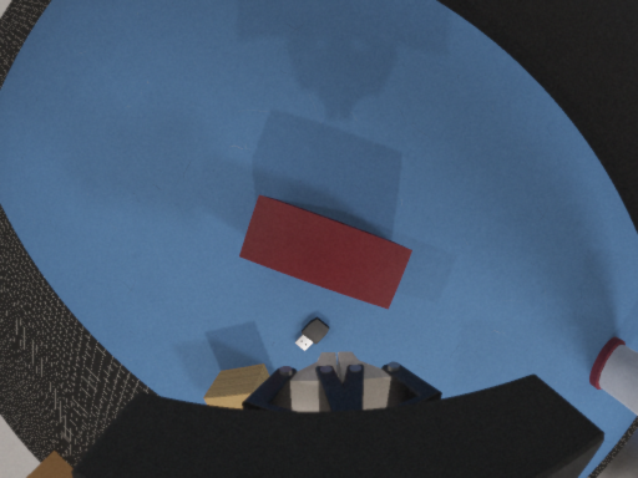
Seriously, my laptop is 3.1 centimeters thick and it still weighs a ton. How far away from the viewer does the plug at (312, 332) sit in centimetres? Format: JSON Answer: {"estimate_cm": 23.2}
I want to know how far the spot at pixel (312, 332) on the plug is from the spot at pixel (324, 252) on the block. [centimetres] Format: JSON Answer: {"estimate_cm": 9.7}
